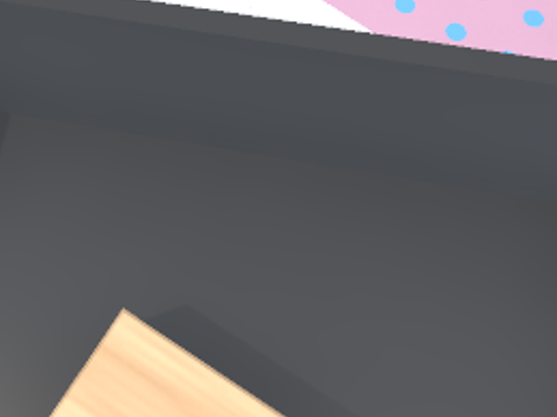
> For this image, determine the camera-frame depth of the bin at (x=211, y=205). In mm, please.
That's 182 mm.
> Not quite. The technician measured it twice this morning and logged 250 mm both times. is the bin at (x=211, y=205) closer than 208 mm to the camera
no
